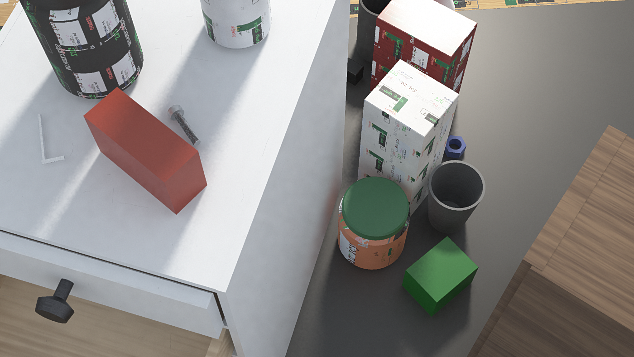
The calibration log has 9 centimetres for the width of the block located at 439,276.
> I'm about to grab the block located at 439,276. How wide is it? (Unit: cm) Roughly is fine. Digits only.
9
